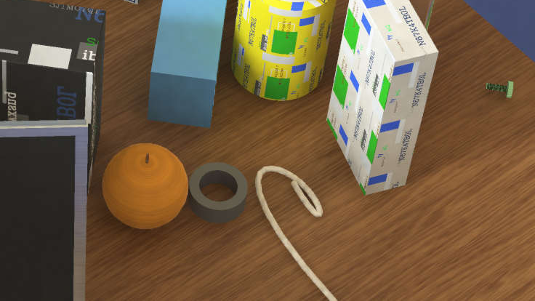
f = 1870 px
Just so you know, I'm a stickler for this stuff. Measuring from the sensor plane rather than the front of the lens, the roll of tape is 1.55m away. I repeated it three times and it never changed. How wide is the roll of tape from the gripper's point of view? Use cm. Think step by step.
Depth ≈ 155.0 cm (your figure)
Edge pixels: (188, 188), (245, 197)
Apparent size = √((245 - 188)² + (197 - 188)²) = 58 px
True size = depth · apparent size / focal length = 155.0 · 58 / 1870 = 4.8 cm
